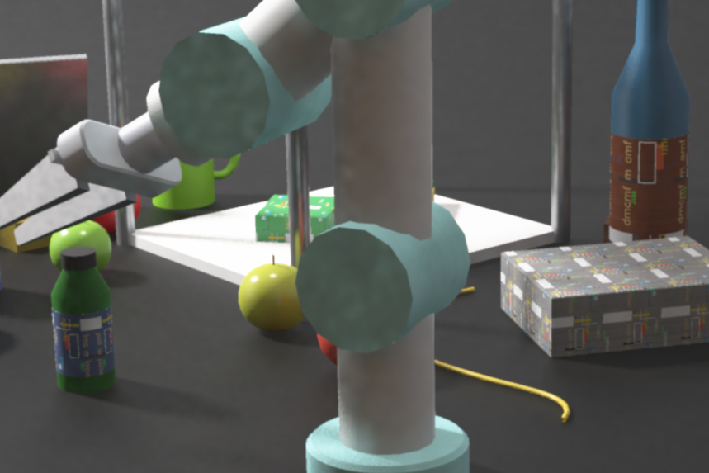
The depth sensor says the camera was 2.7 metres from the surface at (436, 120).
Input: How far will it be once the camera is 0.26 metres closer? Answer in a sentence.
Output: That comes to 2.44 metres.
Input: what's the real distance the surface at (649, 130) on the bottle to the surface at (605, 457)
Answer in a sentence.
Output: It comes to 0.48 metres.
